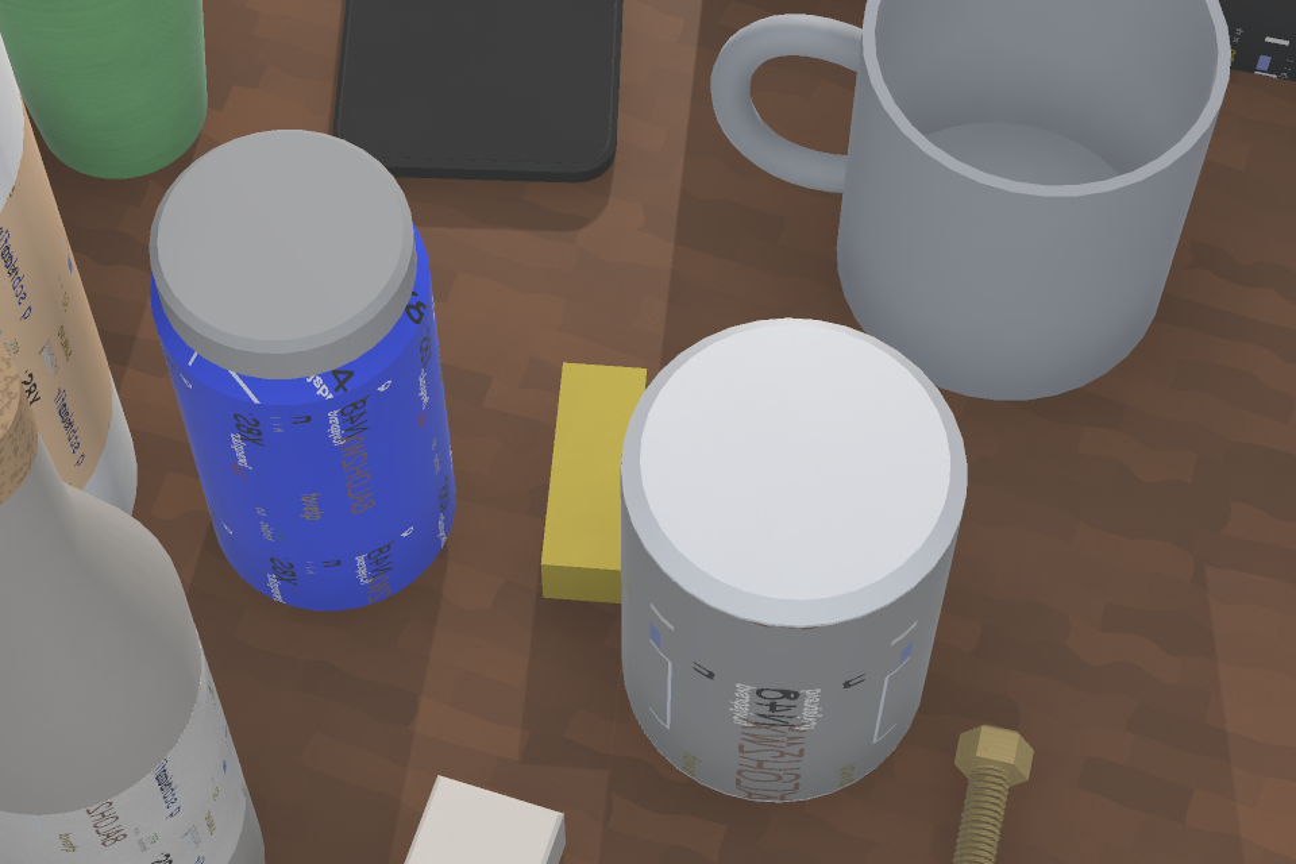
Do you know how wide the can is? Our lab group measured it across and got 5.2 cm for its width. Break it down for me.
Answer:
Actual span ≈ 5.2 cm (given)
Answer: 5.2 cm
